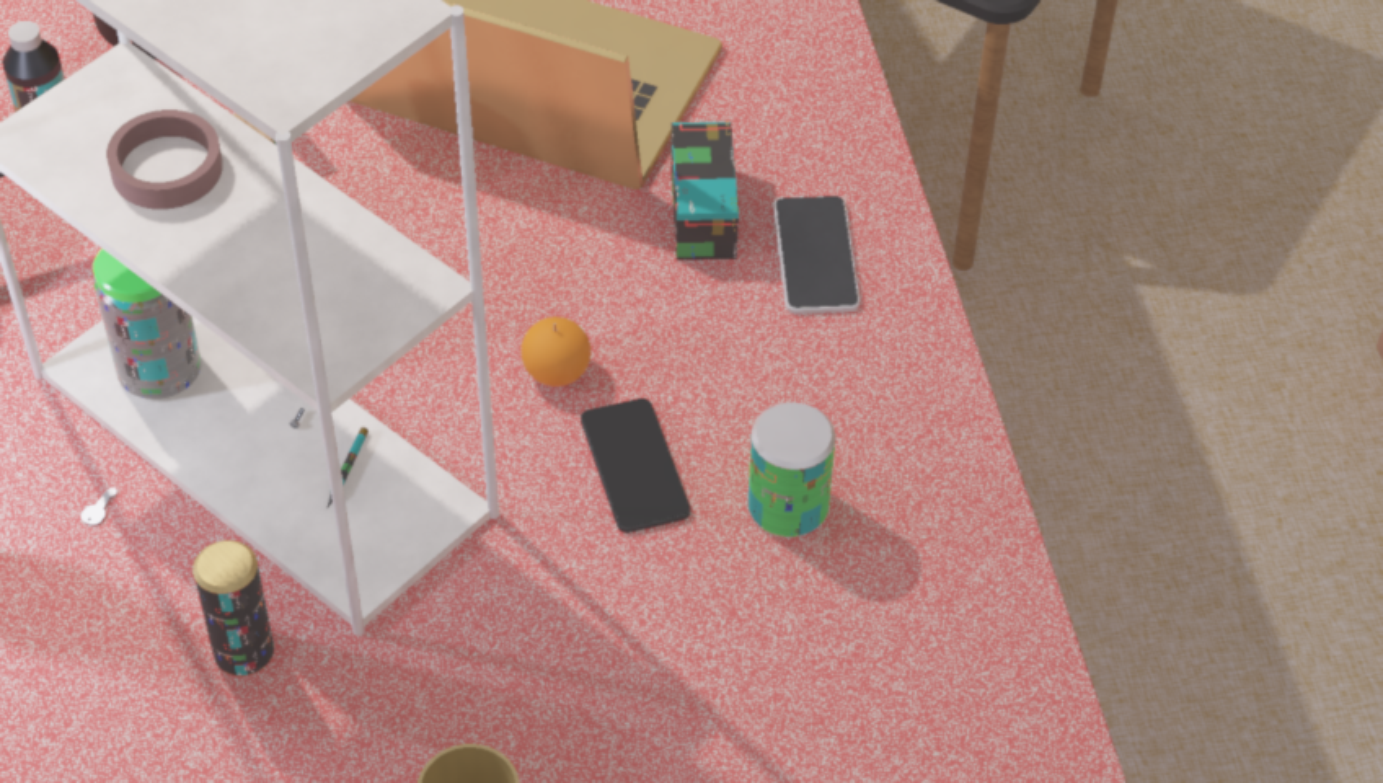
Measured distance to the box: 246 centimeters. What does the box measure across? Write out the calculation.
Distance from the camera ≈ 246.0 cm (your figure)
Edge pixels: (672, 192), (735, 189)
Size in pixels = √((735 - 672)² + (192 - 189)²) = 63 px
Focal length ≈ 2530 px
True size = distance from the camera × size in pixels / focal length = 246.0 × 63 / 2530 = 6.1 cm
